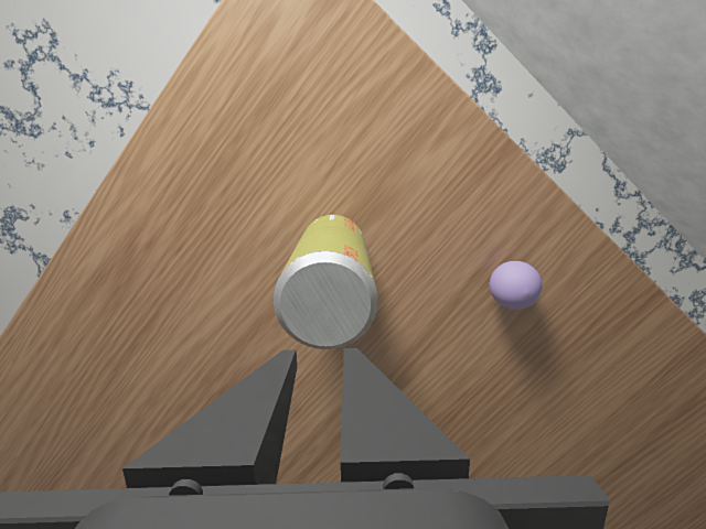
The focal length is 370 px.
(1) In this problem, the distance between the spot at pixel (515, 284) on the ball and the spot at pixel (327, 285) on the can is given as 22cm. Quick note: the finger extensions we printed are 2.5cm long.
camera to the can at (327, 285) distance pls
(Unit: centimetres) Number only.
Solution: 22.7
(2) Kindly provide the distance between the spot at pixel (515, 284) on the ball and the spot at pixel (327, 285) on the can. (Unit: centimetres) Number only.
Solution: 22
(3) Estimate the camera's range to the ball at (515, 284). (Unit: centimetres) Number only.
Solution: 36
